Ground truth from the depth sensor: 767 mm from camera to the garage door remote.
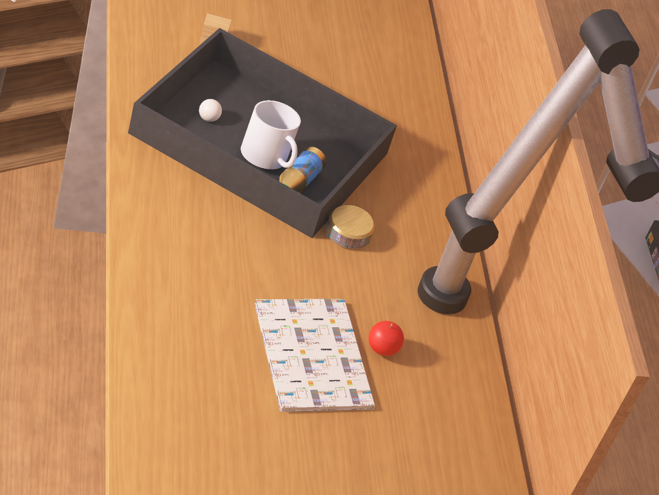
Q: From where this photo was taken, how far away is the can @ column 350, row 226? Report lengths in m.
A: Seen from the camera, the can @ column 350, row 226 lies at a depth of 3.08m.
